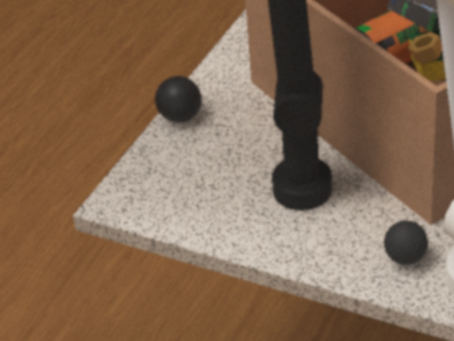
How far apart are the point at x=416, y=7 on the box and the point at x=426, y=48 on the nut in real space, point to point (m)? 0.1 m
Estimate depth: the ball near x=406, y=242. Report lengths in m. 1.6 m
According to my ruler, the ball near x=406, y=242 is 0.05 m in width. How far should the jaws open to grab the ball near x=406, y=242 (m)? 0.05 m
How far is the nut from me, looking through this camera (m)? 1.58 m
